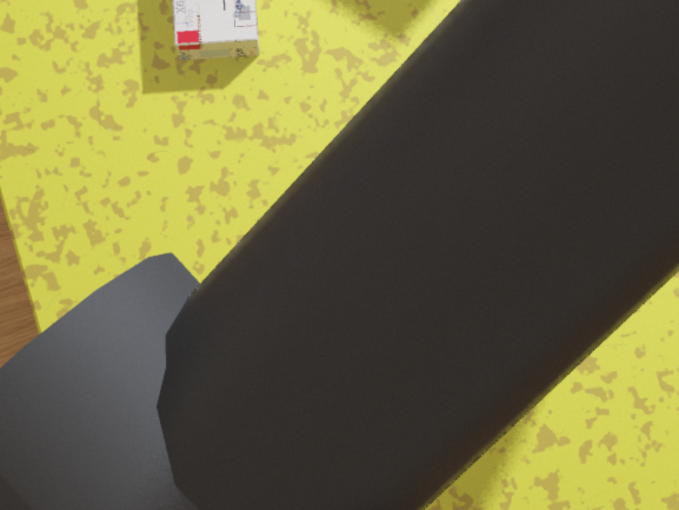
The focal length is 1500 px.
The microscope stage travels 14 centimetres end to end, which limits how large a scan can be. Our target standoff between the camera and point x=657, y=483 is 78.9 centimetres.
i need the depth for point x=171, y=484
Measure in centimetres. 28
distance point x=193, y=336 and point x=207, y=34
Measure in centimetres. 61.1
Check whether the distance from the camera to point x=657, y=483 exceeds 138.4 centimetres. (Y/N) N
